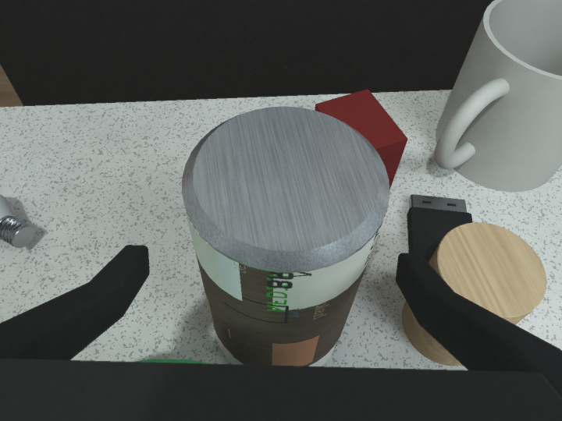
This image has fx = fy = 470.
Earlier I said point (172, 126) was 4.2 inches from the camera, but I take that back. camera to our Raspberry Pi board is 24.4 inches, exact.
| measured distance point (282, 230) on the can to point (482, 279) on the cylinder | 4.1 inches |
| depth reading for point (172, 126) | 12.8 inches |
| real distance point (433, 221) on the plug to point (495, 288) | 3.4 inches |
